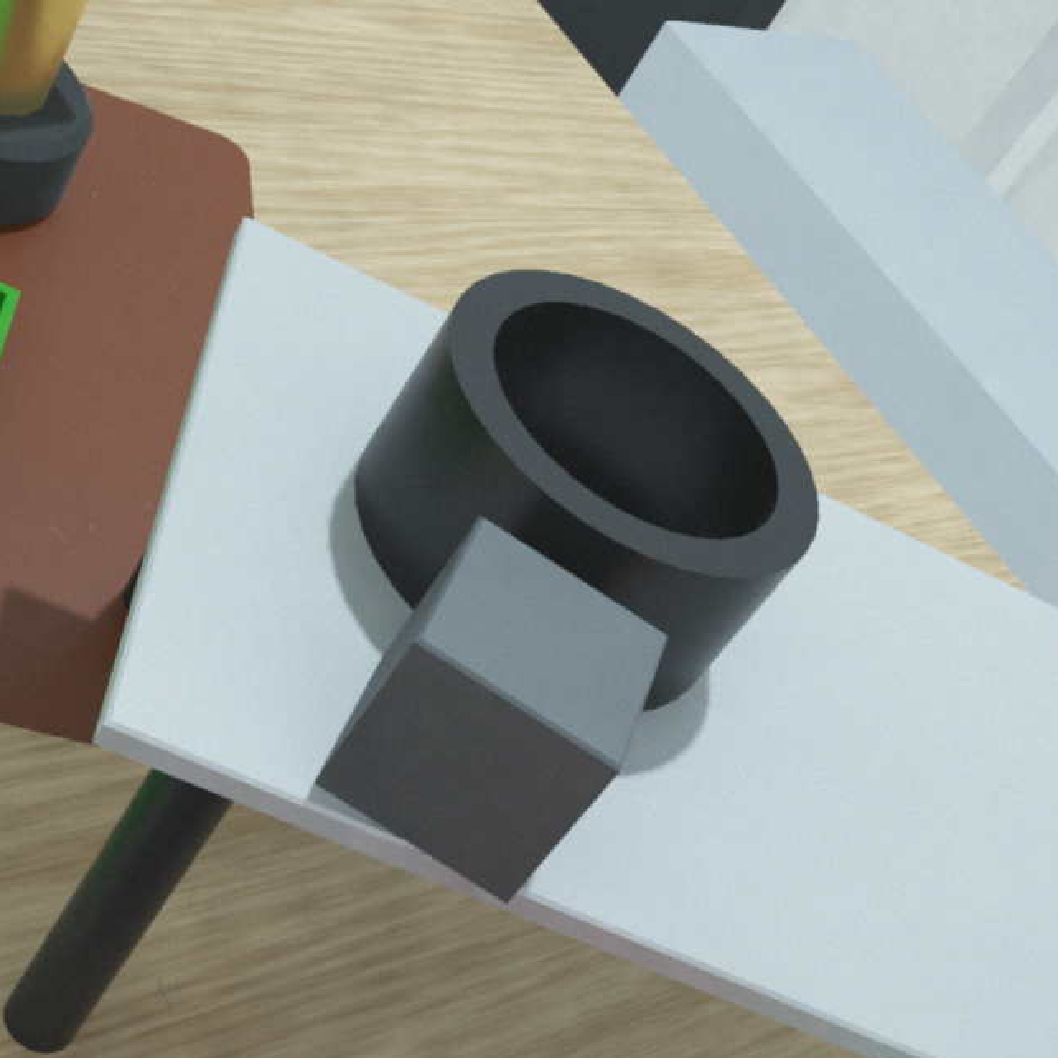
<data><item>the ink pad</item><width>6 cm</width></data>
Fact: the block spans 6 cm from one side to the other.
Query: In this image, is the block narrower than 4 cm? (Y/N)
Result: N
